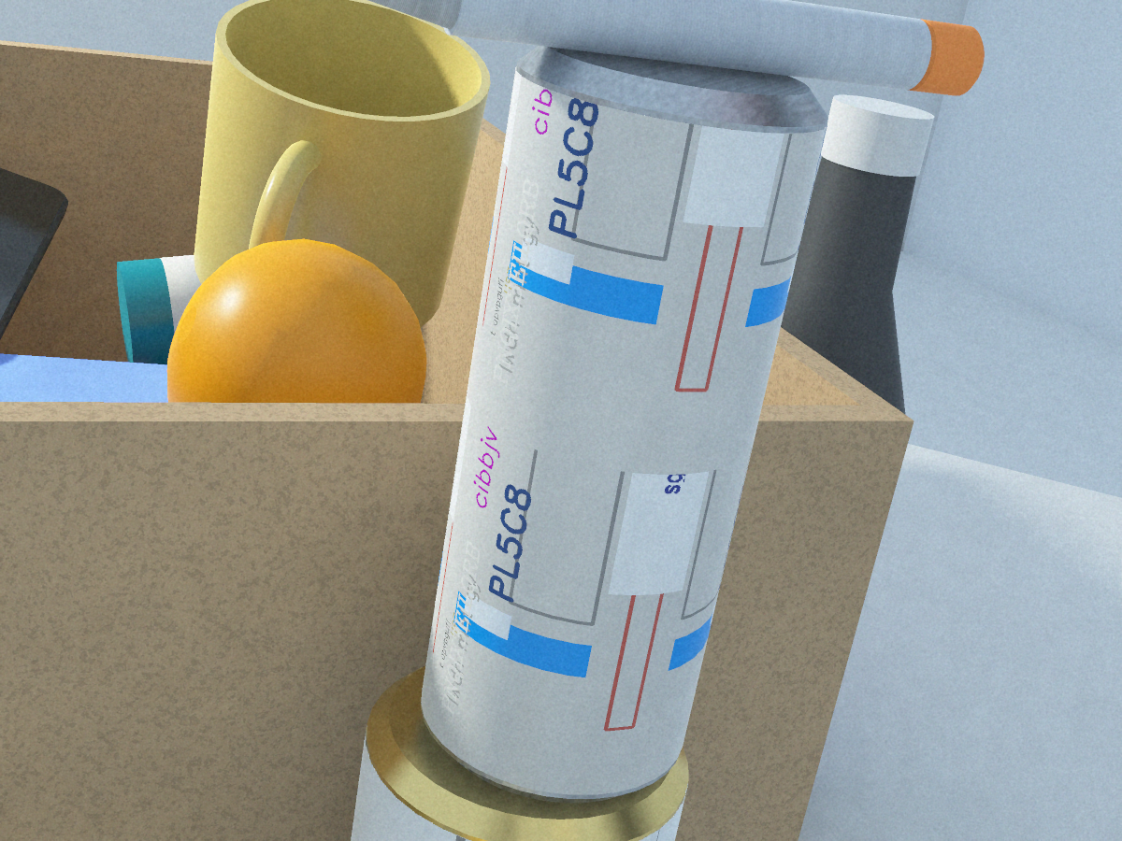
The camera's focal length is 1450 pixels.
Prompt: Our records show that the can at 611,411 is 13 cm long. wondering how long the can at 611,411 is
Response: 13 cm

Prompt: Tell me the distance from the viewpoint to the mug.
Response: 44.3 cm

